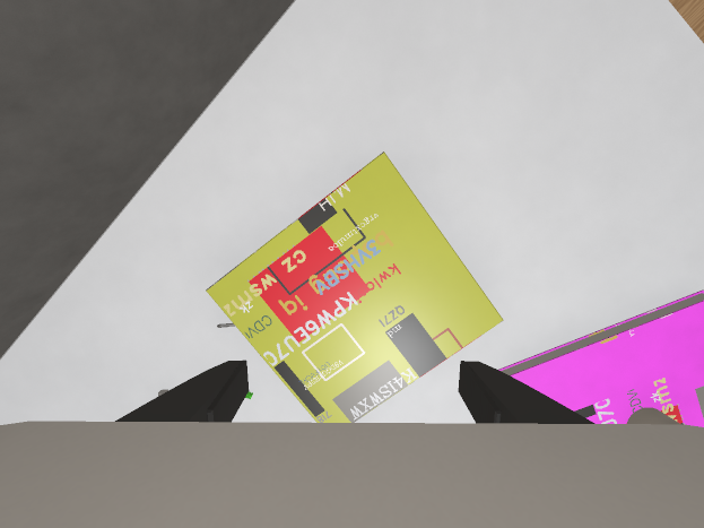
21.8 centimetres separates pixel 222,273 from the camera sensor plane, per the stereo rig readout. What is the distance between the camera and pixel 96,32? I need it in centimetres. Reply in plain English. 25.7 centimetres.
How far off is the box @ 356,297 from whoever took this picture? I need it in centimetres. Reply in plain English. The depth is 19.5 centimetres.
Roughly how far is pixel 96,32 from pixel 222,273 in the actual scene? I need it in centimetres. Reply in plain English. Straight line: 24.6 centimetres.
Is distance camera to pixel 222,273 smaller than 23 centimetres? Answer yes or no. Yes.
